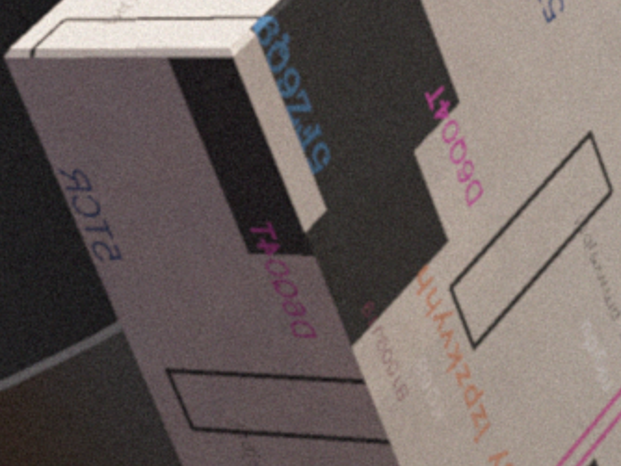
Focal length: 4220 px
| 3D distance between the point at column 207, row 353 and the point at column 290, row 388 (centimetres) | 1.3 |
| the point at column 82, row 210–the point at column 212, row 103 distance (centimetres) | 3.3 |
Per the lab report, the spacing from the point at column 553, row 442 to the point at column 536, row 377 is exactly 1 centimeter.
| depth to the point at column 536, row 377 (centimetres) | 57.6 |
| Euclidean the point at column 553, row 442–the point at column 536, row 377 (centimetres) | 1 |
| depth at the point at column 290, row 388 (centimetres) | 55.5 |
